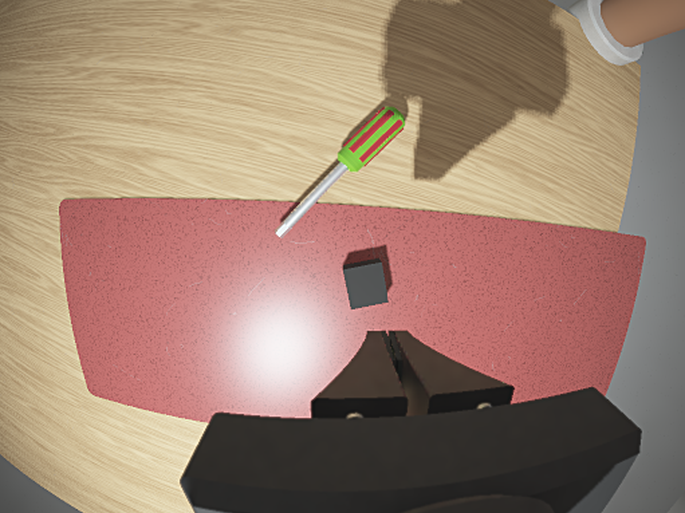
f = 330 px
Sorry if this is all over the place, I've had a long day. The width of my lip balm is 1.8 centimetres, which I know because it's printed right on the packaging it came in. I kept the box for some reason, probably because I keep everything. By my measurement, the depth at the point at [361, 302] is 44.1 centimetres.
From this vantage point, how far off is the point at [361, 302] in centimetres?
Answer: The depth is 44.1 centimetres.
